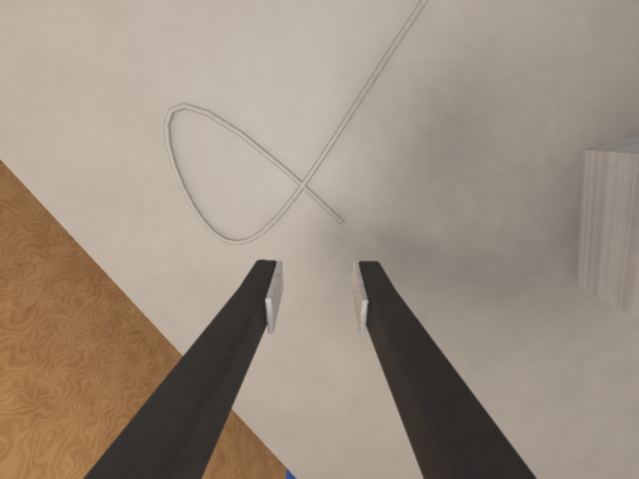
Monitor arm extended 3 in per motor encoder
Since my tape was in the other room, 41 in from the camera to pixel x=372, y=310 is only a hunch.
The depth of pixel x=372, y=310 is 4 in.
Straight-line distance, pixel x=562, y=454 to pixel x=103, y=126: 23 in.
